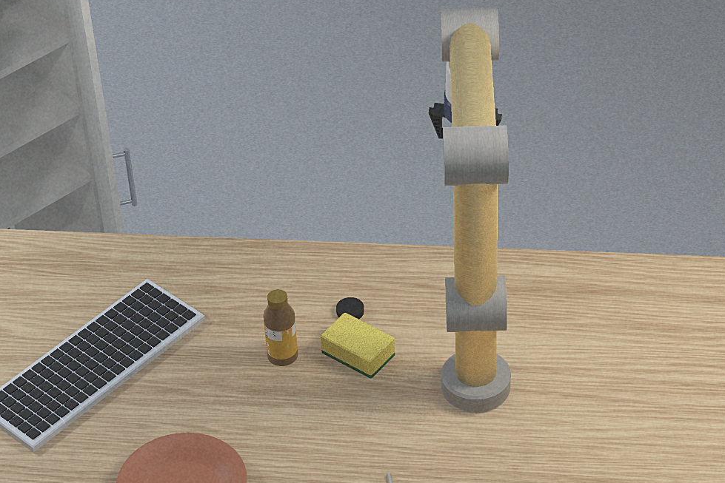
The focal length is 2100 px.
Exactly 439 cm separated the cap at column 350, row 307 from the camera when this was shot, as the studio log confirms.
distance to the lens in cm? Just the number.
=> 439
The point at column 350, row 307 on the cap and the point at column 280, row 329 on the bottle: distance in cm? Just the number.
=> 22
